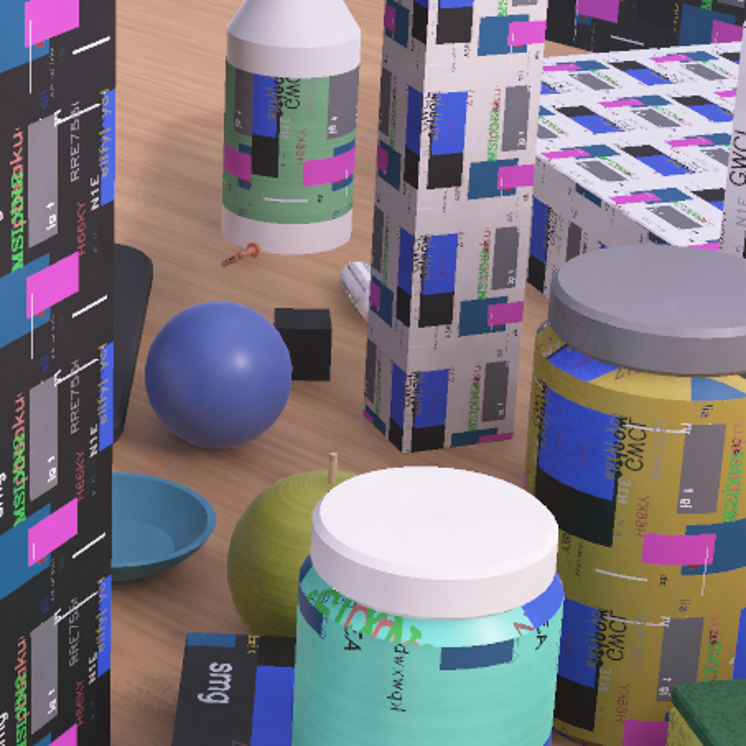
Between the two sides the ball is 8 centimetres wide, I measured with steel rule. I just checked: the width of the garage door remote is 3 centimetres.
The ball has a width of 8 centimetres.
